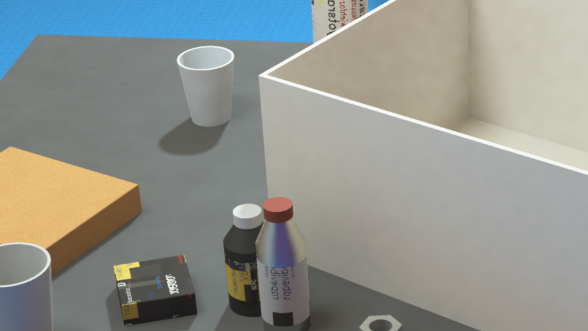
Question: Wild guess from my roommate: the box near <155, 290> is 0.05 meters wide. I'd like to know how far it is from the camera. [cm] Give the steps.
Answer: True size: about 8.0 cm
Endpoints: (118, 296), (192, 284)
Apparent size = sqrt((192 - 118)^2 + (296 - 284)^2) = 75 px
Focal length: about 1510 px
Depth = focal length * true size / apparent size = 1510 * 8.0 / 75 = 161.1 cm
